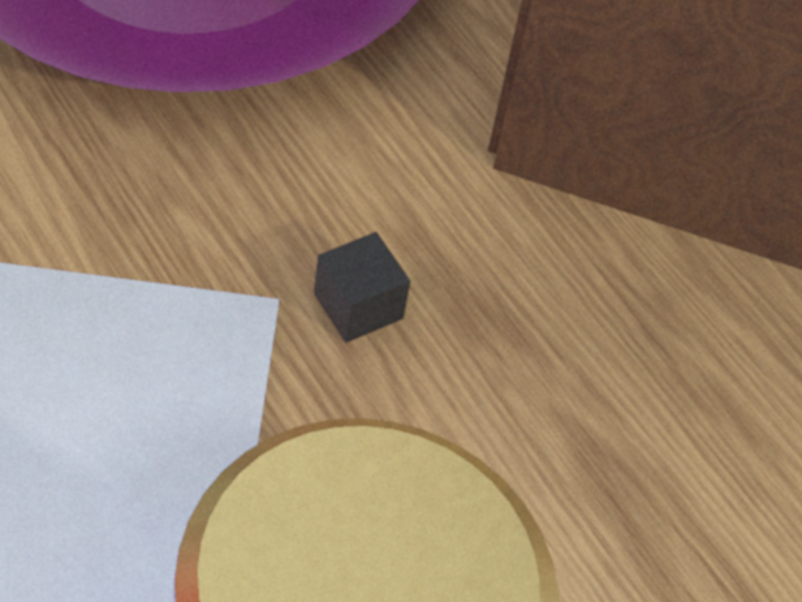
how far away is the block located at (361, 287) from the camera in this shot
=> ~44.9 cm
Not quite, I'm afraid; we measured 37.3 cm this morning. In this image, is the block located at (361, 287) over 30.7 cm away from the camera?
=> yes
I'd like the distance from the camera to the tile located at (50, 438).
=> ~36.4 cm
